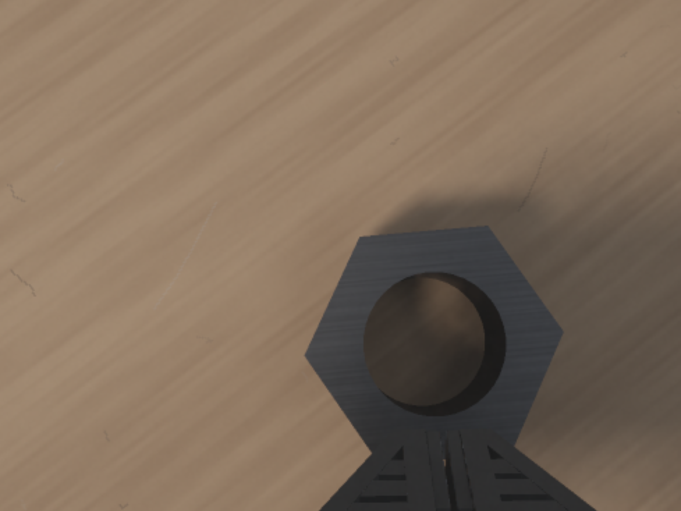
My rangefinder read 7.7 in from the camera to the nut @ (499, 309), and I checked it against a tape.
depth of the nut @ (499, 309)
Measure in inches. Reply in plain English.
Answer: 7.7 in, going by the figure you gave.
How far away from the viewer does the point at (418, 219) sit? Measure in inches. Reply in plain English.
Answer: The camera is 8.8 in from the point at (418, 219).
